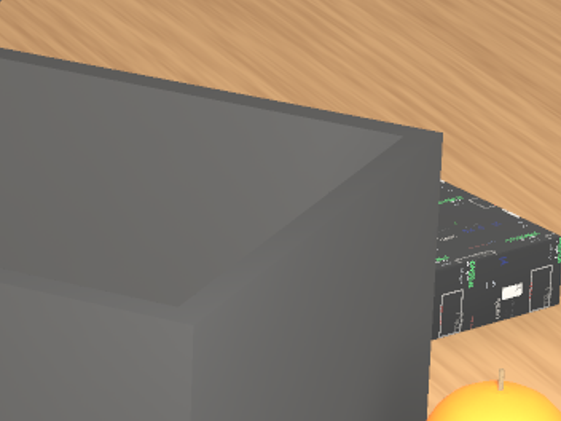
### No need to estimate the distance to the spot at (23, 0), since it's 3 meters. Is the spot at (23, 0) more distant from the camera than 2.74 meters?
yes

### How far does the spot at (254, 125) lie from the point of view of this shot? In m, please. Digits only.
2.16

